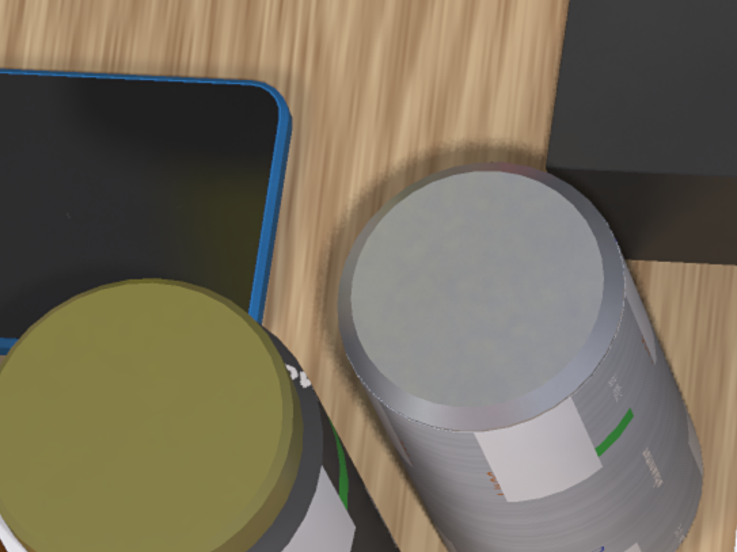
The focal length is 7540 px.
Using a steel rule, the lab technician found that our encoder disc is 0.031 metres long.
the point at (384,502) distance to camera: 1.82 metres.
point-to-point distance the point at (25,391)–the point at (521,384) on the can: 0.11 metres.
